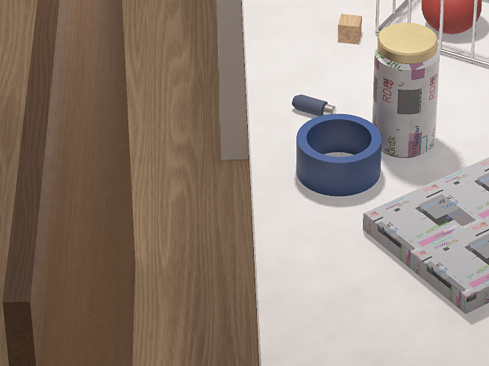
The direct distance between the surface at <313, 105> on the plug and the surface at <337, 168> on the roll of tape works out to 0.17 m.
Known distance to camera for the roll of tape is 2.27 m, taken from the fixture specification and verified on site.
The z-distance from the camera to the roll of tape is 2.27 m.
